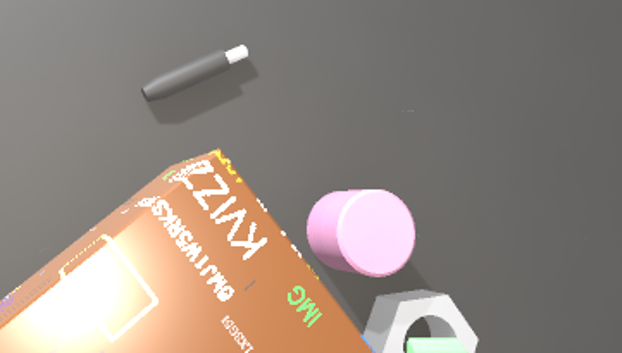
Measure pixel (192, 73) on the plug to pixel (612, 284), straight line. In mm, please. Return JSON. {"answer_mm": 228}
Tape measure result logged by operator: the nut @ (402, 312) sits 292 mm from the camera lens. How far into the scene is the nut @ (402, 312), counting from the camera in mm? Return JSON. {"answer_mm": 292}
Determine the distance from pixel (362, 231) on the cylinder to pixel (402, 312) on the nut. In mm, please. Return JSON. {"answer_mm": 42}
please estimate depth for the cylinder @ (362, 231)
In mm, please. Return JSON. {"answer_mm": 272}
